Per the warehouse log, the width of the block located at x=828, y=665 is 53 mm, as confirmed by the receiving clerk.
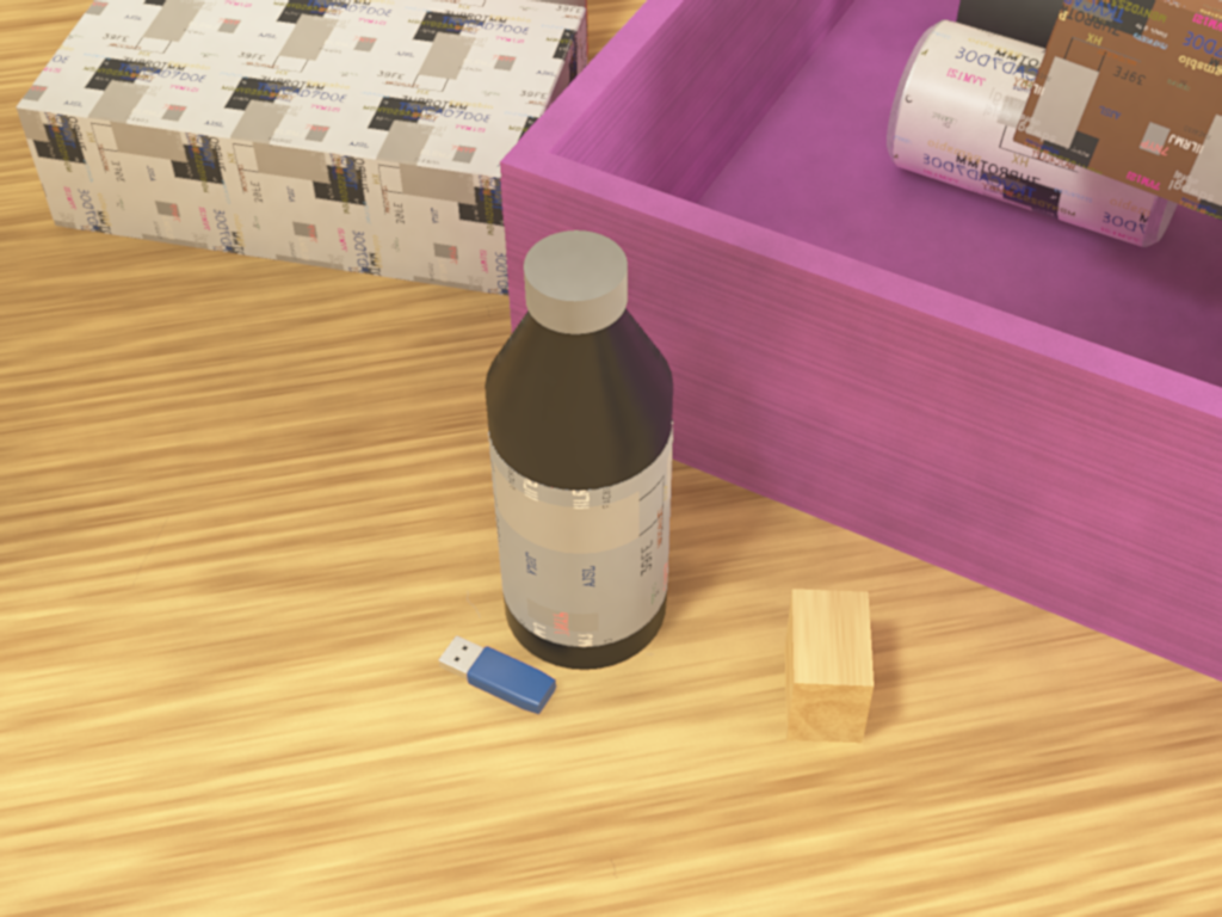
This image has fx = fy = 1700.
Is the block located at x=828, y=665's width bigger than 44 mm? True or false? True
